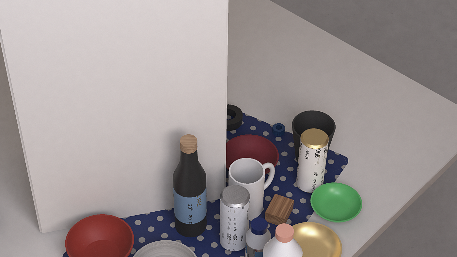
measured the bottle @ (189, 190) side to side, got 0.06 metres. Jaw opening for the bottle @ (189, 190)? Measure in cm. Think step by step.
Actual size = 6.0 cm, as given
No estimate is needed, so the answer is 6.0 cm.
